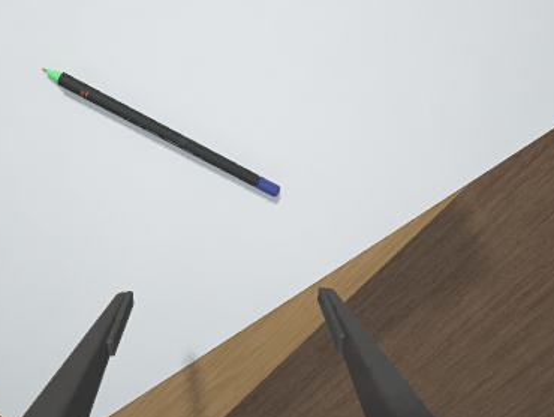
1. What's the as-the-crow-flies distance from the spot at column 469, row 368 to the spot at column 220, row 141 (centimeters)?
around 133.9 centimetres
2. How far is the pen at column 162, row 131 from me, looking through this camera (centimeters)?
around 19.3 centimetres
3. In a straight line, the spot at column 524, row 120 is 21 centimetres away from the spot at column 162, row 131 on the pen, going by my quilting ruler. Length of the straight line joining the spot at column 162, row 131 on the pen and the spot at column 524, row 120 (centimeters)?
21 centimetres
